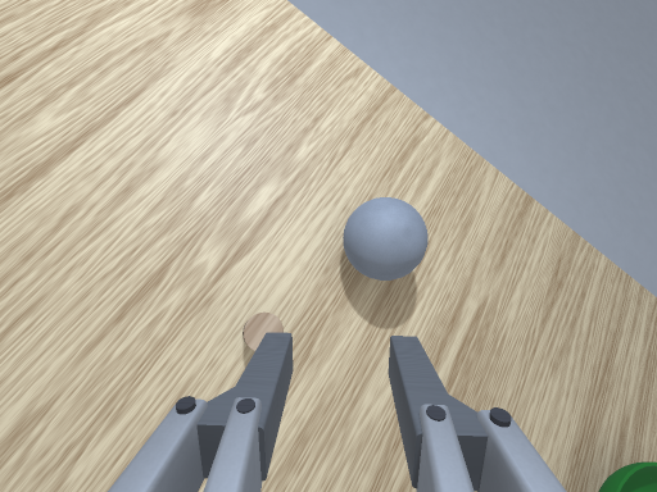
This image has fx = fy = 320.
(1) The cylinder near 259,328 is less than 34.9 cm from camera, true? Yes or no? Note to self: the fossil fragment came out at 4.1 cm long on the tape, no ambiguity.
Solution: Yes
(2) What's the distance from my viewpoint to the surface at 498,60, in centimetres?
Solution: 165.3 cm
